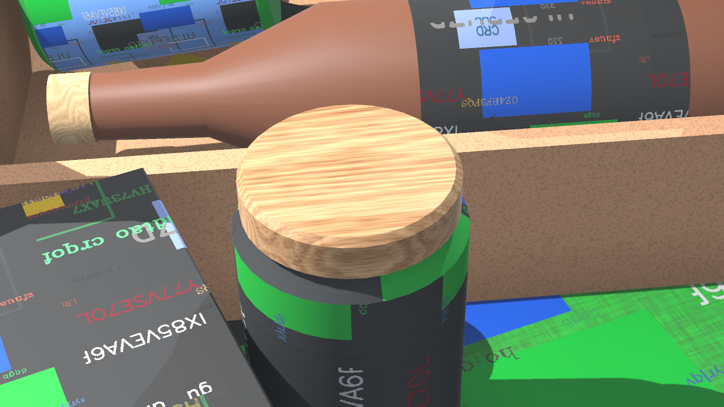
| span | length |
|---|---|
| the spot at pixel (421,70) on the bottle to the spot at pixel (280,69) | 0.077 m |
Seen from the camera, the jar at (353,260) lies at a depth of 0.434 m.
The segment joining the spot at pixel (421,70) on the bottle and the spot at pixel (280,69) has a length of 0.077 m.
